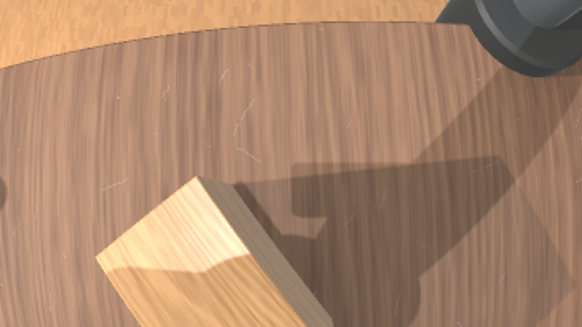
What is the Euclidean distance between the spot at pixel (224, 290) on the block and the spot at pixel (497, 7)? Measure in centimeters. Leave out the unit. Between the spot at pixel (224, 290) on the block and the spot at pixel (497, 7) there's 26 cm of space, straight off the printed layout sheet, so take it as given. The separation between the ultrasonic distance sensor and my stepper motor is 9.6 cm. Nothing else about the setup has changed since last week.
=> 26
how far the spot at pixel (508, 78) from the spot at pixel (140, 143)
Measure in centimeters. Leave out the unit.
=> 28
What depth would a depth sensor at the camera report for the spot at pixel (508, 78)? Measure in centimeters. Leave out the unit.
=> 26.1
